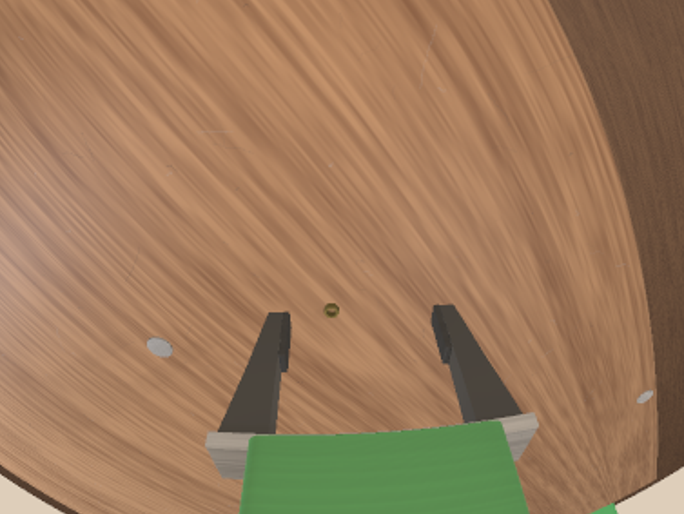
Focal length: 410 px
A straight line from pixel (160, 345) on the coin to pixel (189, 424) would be 12 cm long.
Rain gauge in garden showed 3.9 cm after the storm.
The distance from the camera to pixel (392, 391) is 34 cm.
